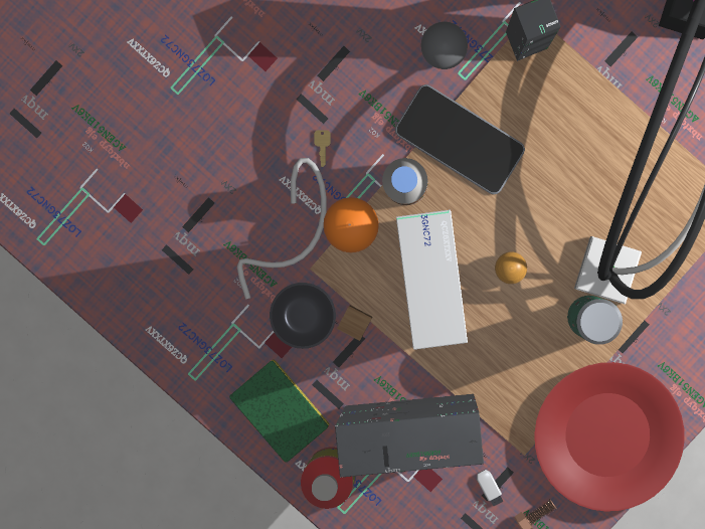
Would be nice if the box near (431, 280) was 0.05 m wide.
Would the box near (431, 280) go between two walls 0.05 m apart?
Nope
